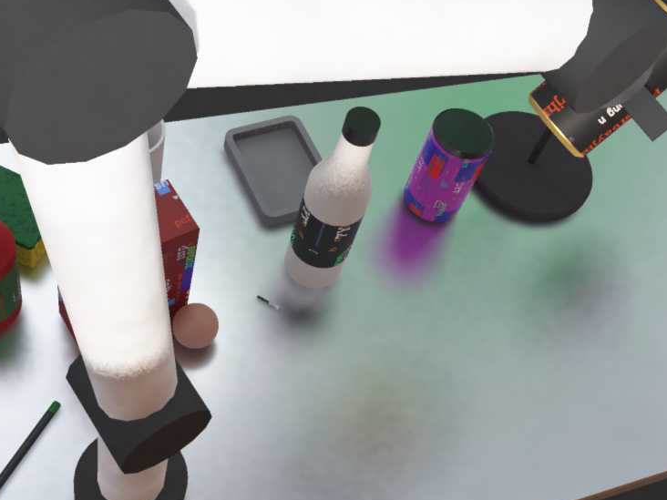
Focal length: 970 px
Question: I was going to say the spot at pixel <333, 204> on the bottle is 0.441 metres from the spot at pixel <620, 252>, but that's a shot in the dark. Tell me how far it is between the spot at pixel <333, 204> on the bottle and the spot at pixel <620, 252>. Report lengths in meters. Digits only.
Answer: 0.396

